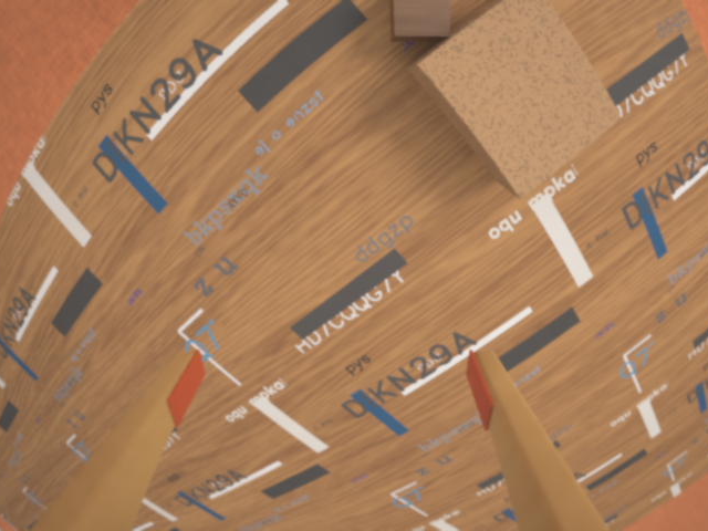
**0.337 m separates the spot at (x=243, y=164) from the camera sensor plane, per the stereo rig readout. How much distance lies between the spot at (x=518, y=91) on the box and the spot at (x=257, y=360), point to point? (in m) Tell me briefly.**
It comes to 0.352 m.

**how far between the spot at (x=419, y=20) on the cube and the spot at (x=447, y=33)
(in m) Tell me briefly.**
I get 0.022 m.

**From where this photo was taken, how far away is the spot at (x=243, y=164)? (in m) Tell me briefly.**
0.337 m.

